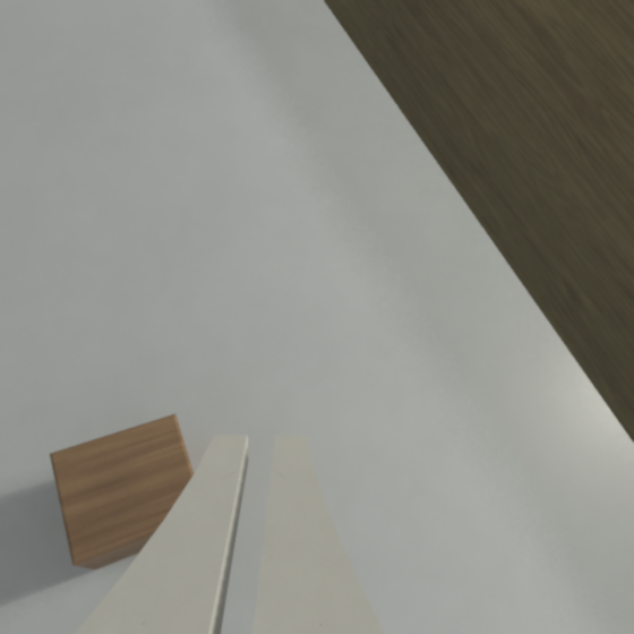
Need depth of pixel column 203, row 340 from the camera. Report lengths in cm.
26.5 centimetres
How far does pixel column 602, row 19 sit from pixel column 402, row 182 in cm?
33.6 centimetres
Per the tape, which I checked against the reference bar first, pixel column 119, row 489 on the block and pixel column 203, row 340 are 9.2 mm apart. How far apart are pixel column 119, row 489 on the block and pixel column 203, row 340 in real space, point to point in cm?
I think there's been a mix-up: it looks like 9.2 centimetres, not 9.2 mm.
